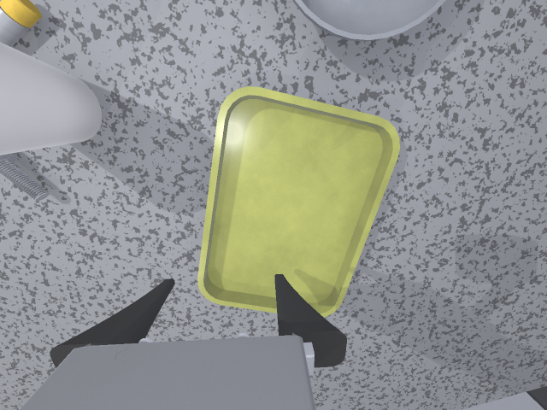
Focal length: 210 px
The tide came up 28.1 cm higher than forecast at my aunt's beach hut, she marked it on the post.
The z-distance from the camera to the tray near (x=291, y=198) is 21.2 cm.
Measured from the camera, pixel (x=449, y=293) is 25.8 cm away.
